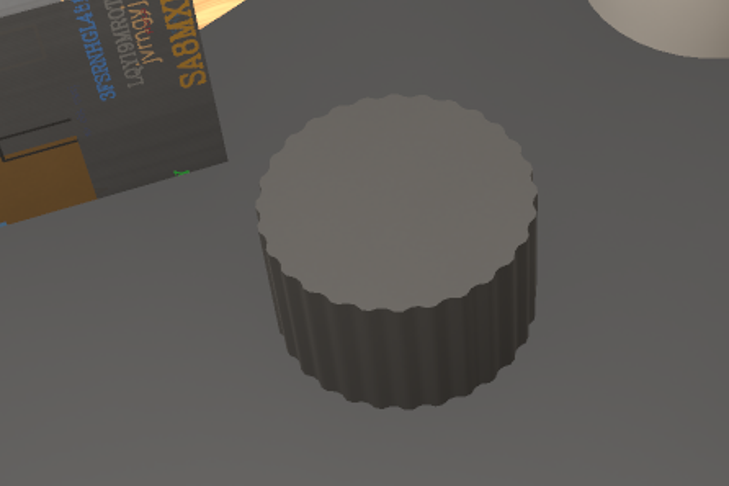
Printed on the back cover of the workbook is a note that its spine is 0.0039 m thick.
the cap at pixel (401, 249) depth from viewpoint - 0.22 m
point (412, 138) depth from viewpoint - 0.24 m
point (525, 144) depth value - 0.27 m
